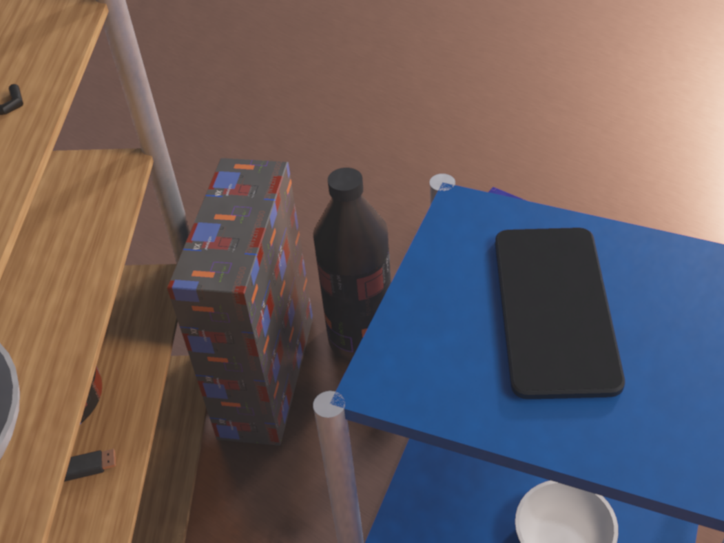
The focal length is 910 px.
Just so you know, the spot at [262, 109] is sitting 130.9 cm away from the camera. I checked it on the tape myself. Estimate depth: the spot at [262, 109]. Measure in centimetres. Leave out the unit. 130.9
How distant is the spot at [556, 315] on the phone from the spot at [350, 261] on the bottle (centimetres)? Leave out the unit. 26.6
